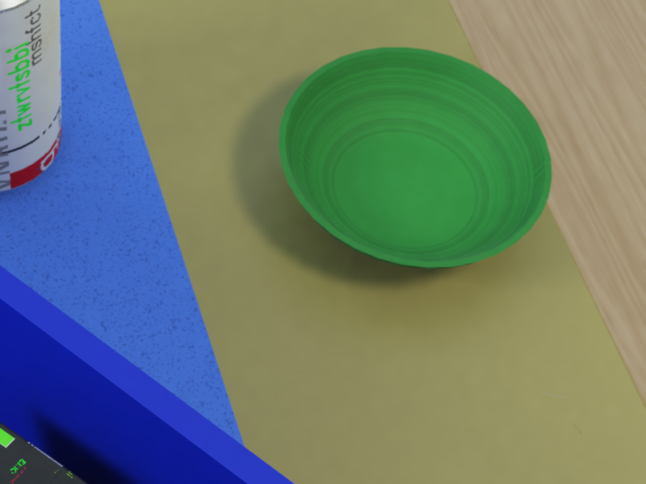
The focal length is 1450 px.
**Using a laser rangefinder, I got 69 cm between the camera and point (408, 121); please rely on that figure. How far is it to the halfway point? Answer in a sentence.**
It works out to 34.5 cm.

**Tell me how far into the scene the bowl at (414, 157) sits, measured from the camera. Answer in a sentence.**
The range from the camera to the bowl at (414, 157) is 68.2 cm.

